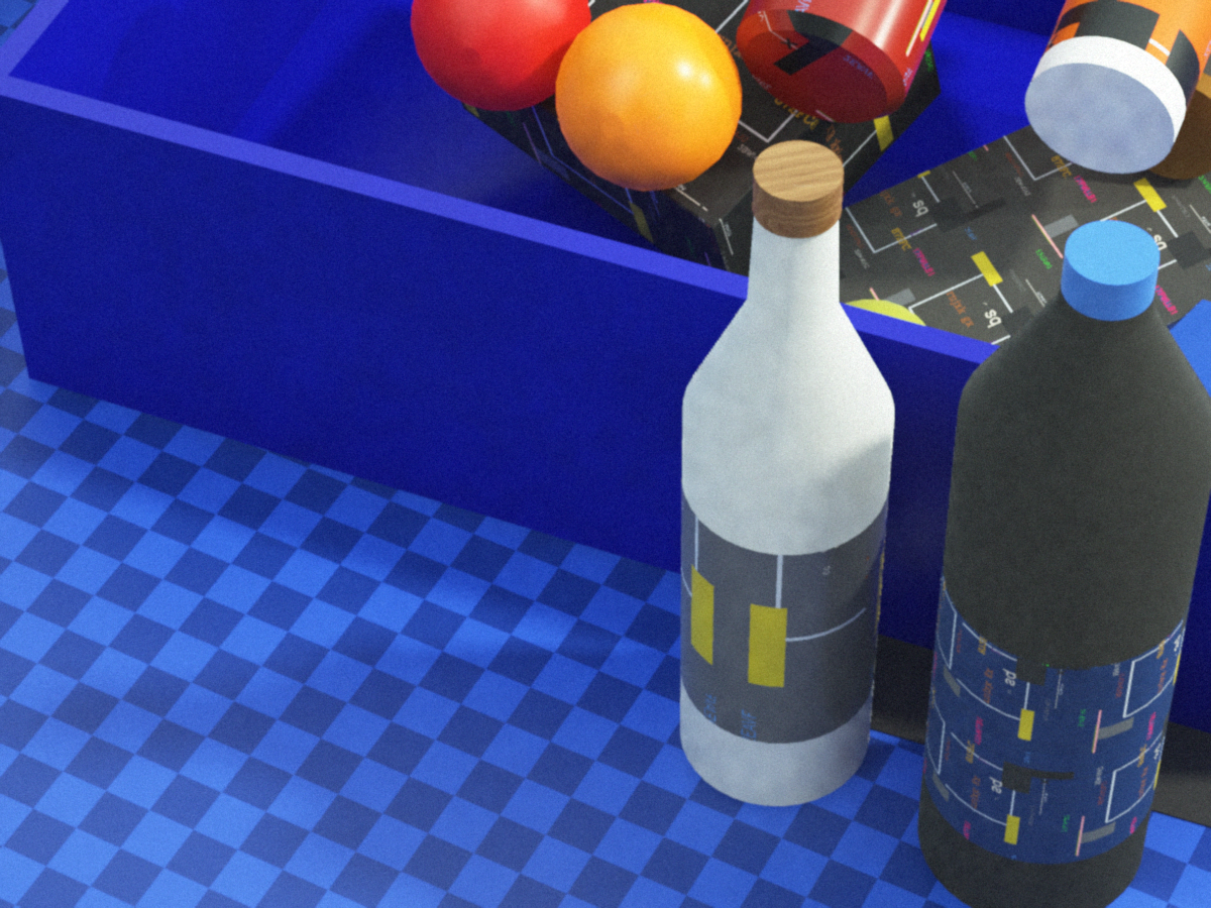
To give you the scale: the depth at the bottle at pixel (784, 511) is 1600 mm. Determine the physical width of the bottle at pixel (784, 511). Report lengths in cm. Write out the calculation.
Distance from the camera = 160.0 cm (your figure)
Edge pixels: (683, 472), (889, 474)
Span in the image = sqrt((889 - 683)**2 + (474 - 472)**2) = 206 px
Focal length ~ 3220 px
True span = distance from the camera * span in the image / focal length = 160.0 * 206 / 3220 = 10.2 cm
